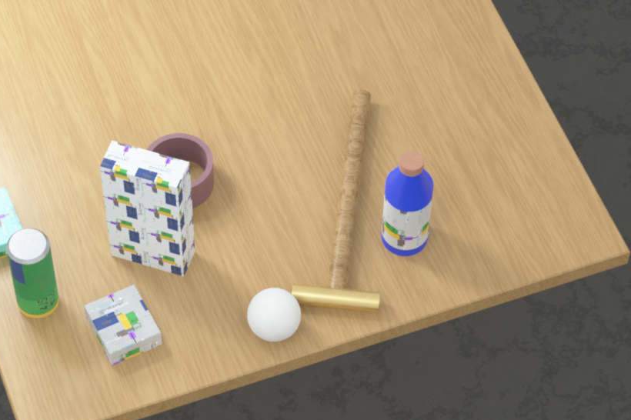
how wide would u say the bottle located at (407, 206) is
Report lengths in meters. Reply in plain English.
About 0.06 m.
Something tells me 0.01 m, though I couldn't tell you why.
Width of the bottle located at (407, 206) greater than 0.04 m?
yep
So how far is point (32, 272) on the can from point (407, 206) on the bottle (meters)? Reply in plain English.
Around 0.47 m.
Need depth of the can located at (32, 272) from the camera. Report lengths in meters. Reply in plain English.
2.51 m or so.
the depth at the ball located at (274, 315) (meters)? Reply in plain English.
Roughly 2.52 m.
